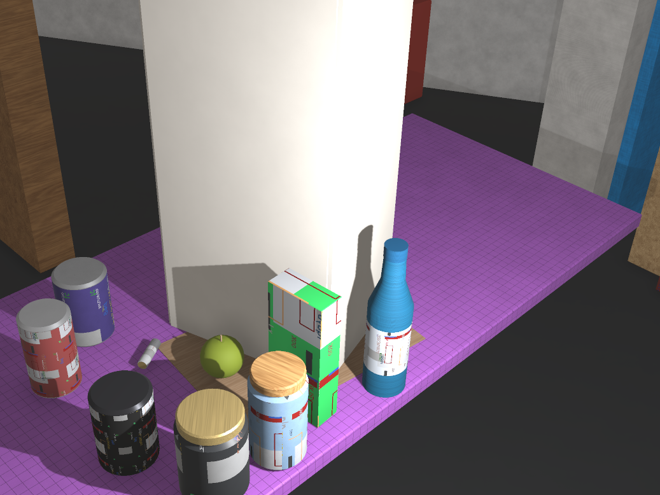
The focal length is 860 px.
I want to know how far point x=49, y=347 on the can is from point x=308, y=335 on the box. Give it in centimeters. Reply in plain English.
33.1 centimetres
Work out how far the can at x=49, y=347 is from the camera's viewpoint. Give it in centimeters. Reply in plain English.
I'd estimate 109.2 centimetres.
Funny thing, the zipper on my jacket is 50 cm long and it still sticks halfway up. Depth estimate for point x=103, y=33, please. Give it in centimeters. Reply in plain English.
I'd estimate 385.1 centimetres.
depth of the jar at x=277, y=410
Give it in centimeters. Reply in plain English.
Estimated at 99.1 centimetres.
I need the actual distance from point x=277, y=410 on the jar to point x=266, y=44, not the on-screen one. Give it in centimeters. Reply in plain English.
Around 41.1 centimetres, point to point.
